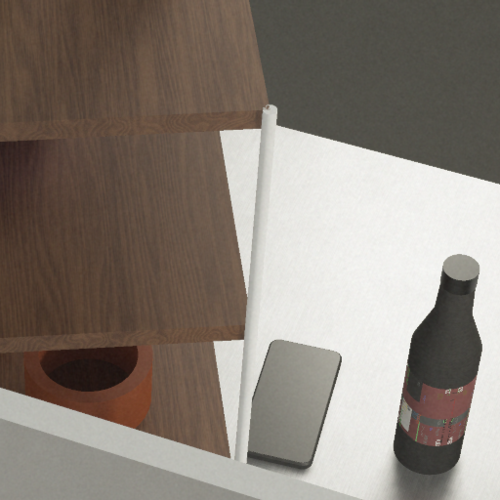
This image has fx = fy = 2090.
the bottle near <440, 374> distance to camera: 1.74 m
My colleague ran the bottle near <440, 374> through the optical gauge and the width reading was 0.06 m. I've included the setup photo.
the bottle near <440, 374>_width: 0.06 m
